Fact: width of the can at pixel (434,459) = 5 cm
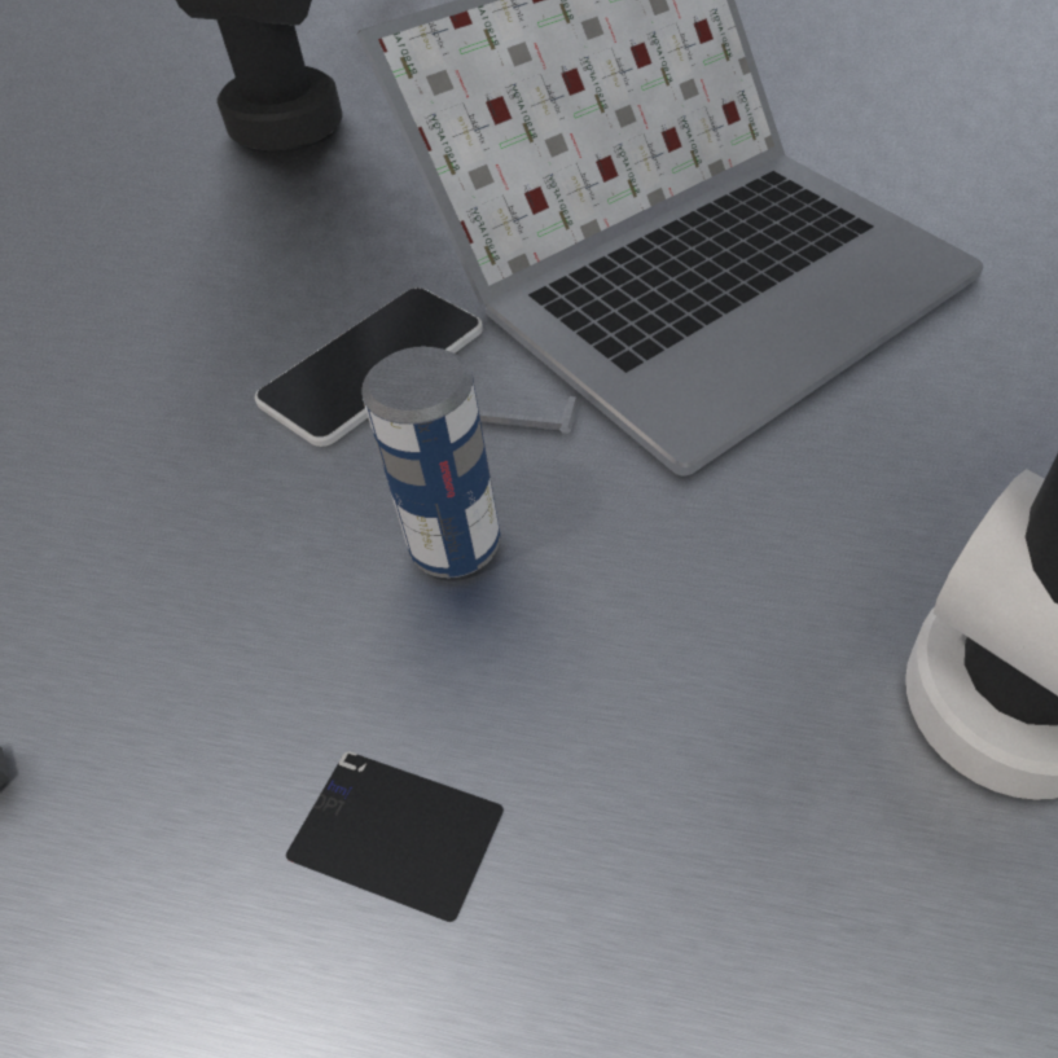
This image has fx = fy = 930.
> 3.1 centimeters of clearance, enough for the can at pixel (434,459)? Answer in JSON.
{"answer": false}
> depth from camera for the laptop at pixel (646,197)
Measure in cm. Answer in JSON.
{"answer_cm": 75.6}
